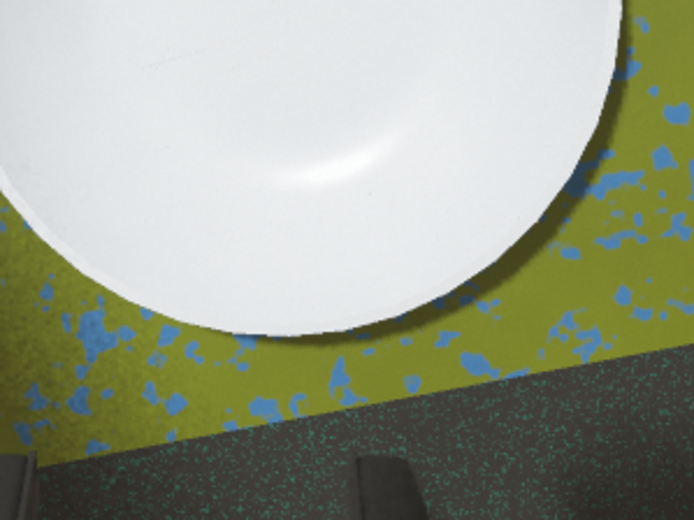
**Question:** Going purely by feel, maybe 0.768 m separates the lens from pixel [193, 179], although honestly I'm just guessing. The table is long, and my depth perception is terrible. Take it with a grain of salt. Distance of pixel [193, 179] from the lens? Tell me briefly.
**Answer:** The depth is 0.364 m.

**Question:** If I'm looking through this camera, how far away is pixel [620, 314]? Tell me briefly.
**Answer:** Close to 0.389 m.

